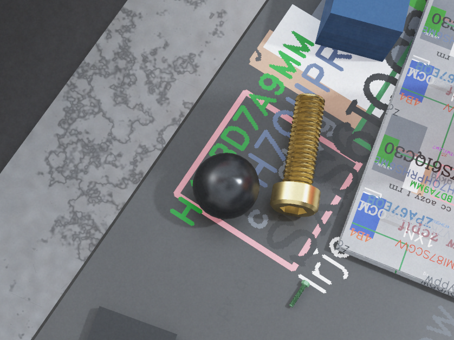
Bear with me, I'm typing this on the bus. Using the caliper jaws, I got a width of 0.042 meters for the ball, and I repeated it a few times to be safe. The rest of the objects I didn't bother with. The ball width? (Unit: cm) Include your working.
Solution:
Actual size ~ 4.2 cm, as given
No estimate is needed, so the answer is 4.2 cm.
